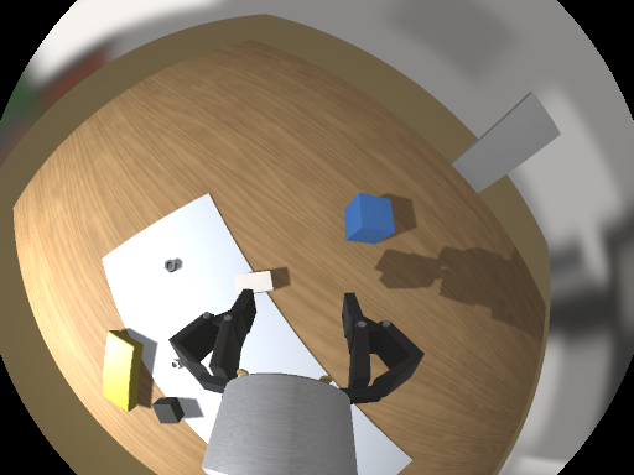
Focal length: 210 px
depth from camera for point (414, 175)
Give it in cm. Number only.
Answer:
44.7
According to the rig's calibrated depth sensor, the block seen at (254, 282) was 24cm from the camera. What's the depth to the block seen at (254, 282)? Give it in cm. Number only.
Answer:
24
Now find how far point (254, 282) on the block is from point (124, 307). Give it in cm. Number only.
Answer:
19.6
